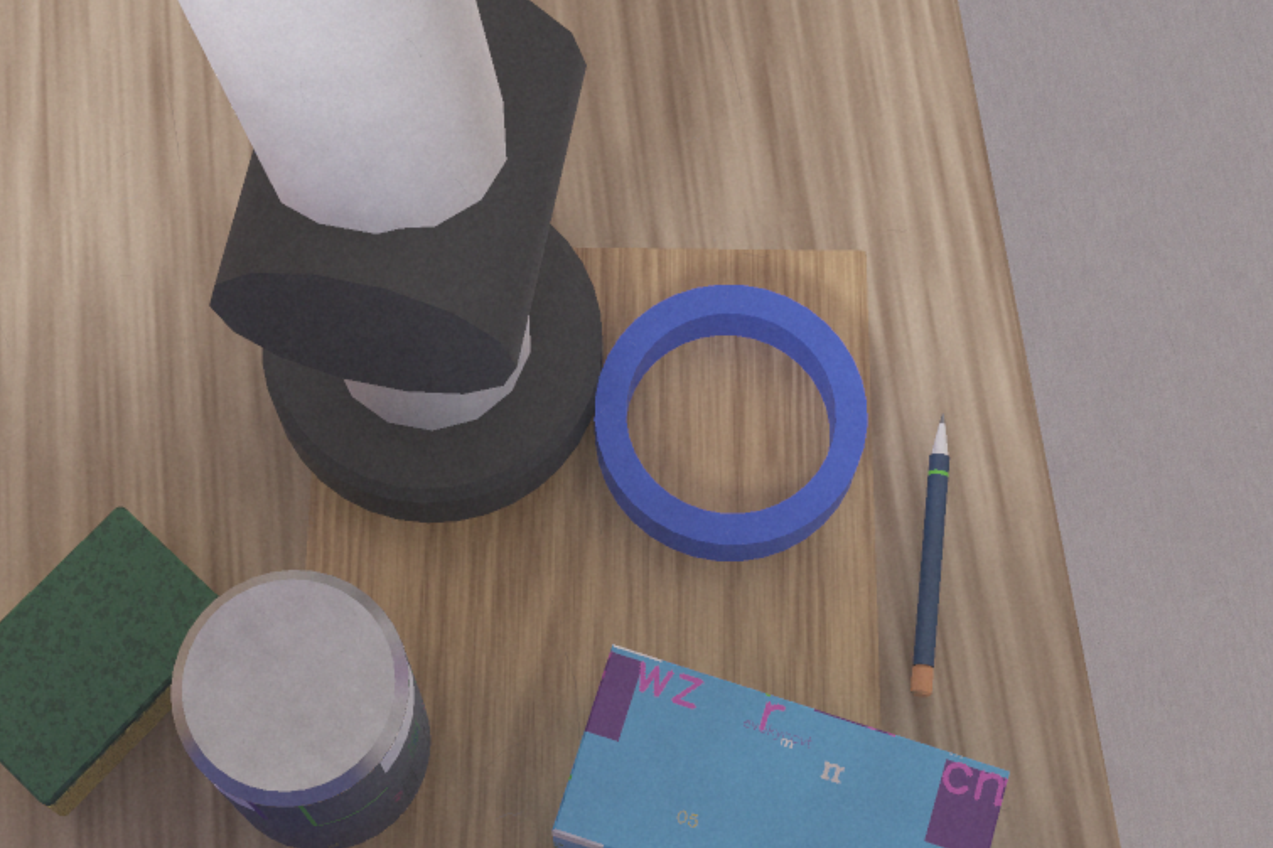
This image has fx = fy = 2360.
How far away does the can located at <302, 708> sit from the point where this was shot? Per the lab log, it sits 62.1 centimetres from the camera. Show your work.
Distance = 62.1 cm (given)
So the depth is 62.1 cm.
